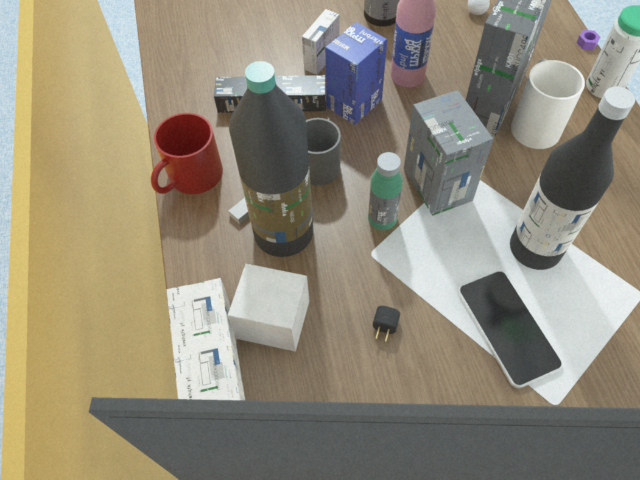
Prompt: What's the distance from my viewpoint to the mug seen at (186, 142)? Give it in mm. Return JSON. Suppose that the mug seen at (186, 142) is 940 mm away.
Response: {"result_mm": 940}

